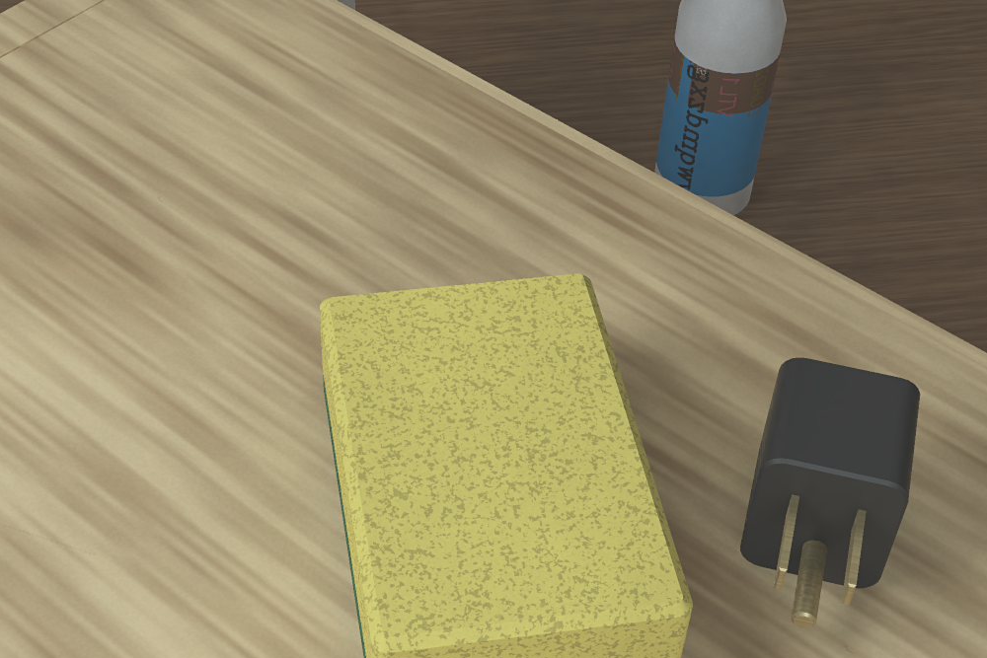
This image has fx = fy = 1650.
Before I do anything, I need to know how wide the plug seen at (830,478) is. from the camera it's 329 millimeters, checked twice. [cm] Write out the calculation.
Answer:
Distance = 32.9 cm (from the question)
Edges: (753, 482), (903, 513)
Size in the image = sqrt((903 - 753)^2 + (513 - 482)^2) = 153 px
True size = distance * size in the image / focal length = 32.9 * 153 / 1650 = 3.1 cm
